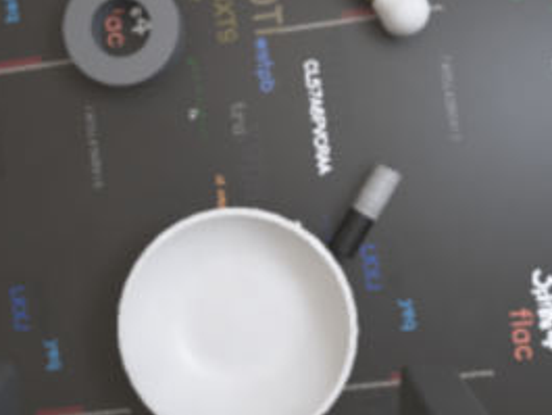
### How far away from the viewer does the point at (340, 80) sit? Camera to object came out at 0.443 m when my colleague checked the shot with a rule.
0.443 m

